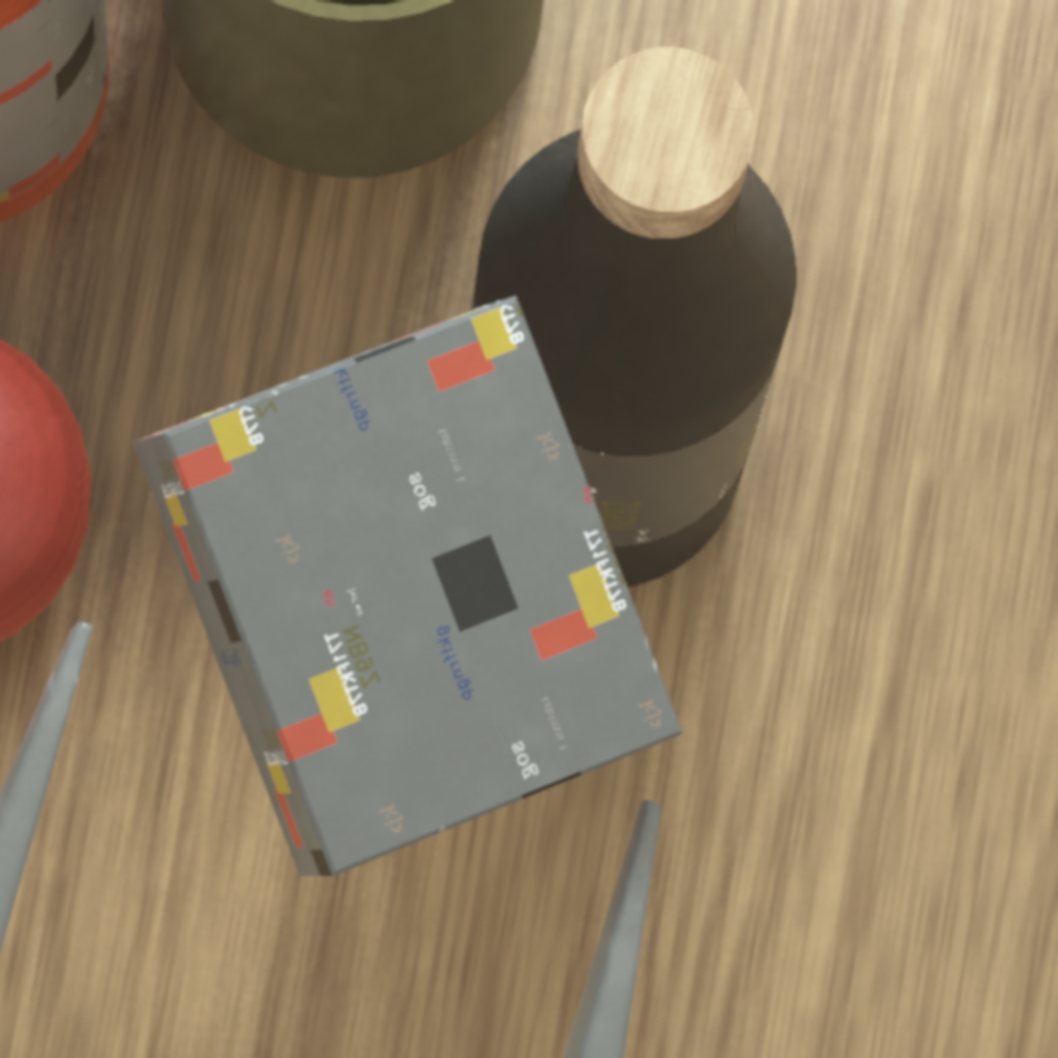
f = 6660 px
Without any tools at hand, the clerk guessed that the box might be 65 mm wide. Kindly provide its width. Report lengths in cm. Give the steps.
Depth ≈ 116.3 cm
Endpoints: (219, 663), (599, 517)
Apparent size = √((599 − 219)² + (663 − 517)²) = 407 px
Physical size = depth × apparent size ÷ focal length = 116.3 × 407 ÷ 6660 = 7.1 cm
